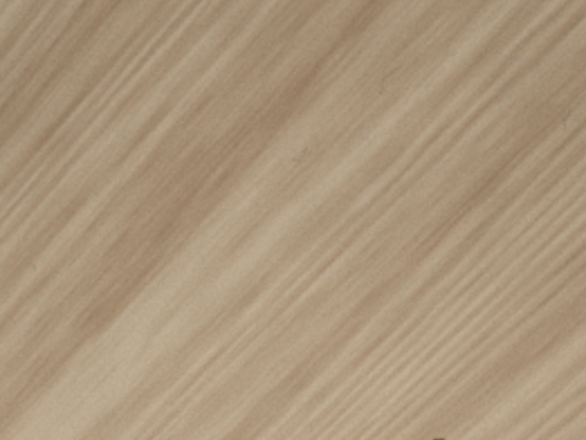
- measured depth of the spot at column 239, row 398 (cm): 20
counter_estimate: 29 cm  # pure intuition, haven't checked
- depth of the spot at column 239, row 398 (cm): 20
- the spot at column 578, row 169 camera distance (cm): 18
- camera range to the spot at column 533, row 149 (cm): 18
